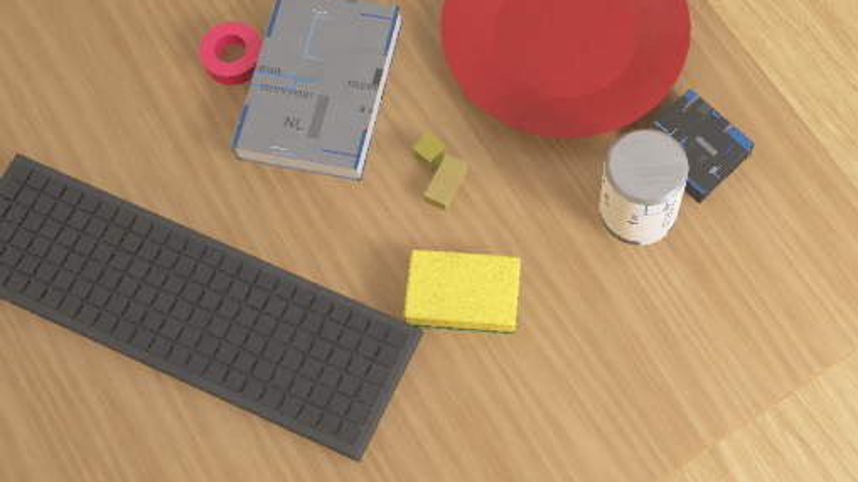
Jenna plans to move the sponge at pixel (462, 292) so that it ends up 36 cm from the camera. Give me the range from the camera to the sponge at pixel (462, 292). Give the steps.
Real span ≈ 10.1 cm
Edge pixels: (406, 287), (517, 295)
Span in the image = √((517 - 406)² + (295 - 287)²) = 111 px
Focal length ≈ 1320 px
Distance = focal length · real span / span in the image = 1320 · 10.1 / 111 = 120.1 cm
